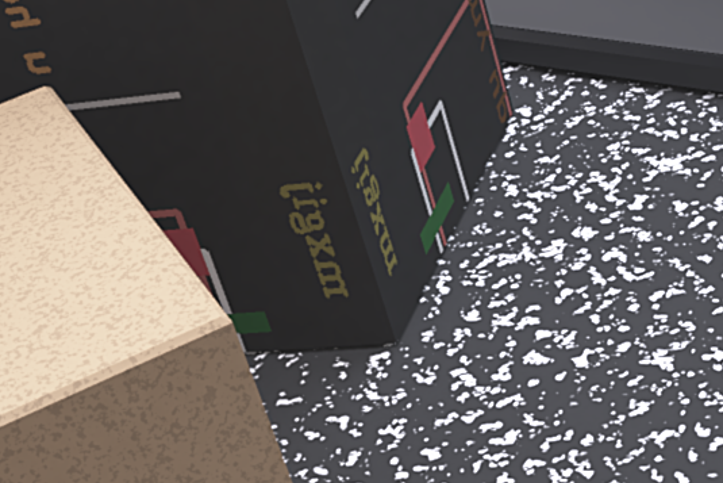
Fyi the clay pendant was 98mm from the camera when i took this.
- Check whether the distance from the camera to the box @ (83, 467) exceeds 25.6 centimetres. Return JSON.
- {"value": false}
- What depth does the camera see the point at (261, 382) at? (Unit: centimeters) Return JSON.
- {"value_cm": 30.6}
